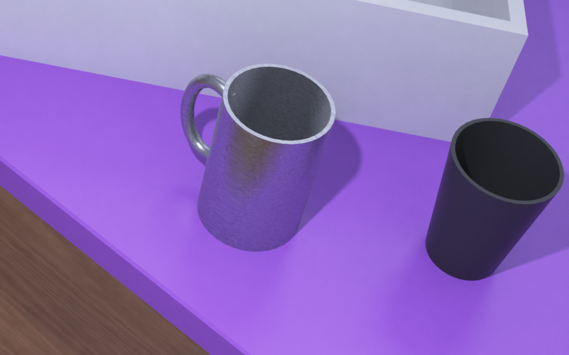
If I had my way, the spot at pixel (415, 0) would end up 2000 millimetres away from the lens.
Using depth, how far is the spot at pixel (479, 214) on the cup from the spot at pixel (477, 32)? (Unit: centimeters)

15.5 centimetres

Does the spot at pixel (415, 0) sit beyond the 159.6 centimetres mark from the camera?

no

